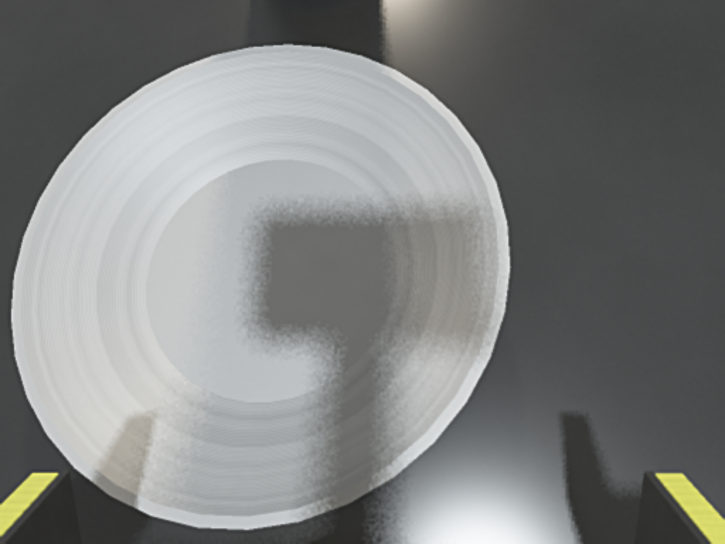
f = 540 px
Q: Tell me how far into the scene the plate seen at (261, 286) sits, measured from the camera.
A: around 0.178 m
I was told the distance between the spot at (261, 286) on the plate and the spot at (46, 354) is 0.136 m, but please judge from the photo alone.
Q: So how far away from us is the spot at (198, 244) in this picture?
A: around 0.186 m
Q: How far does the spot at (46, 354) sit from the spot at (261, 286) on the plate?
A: around 0.067 m
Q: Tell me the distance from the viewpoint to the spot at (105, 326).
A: around 0.174 m
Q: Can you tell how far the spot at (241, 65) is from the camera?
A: around 0.187 m
